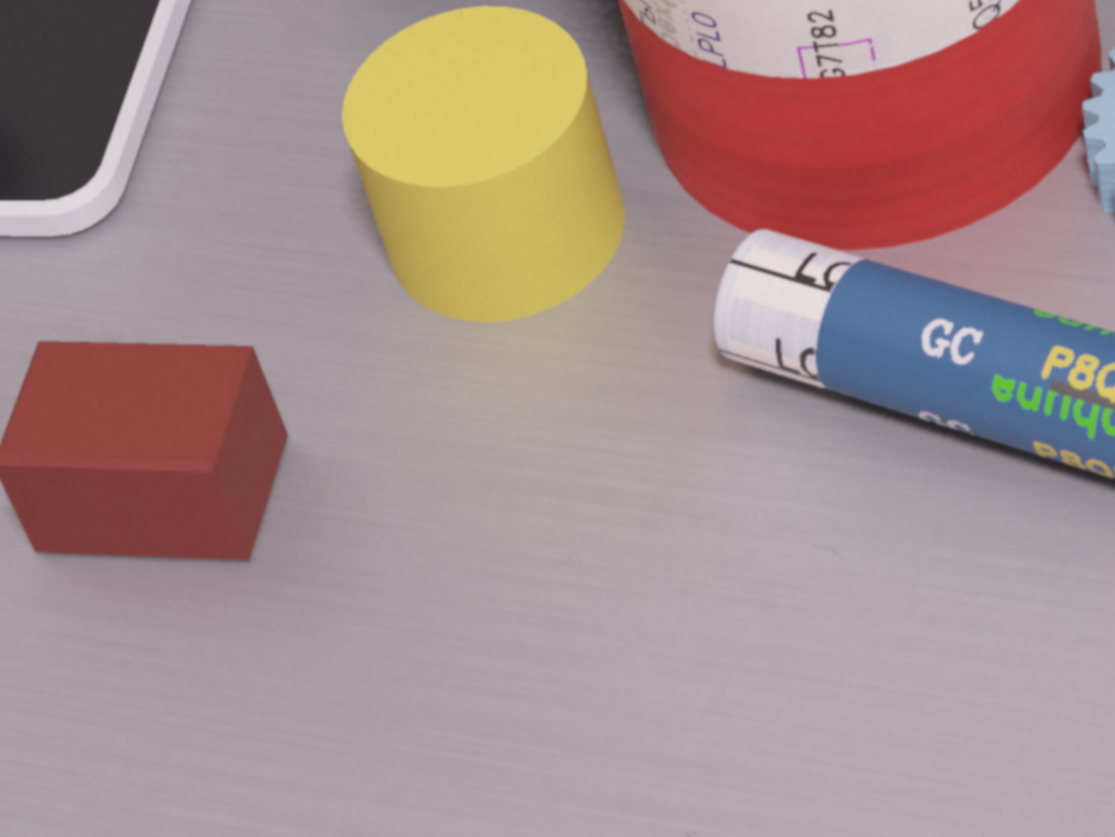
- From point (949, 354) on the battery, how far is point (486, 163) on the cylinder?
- 81 mm.
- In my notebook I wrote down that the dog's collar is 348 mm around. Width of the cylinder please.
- 39 mm.
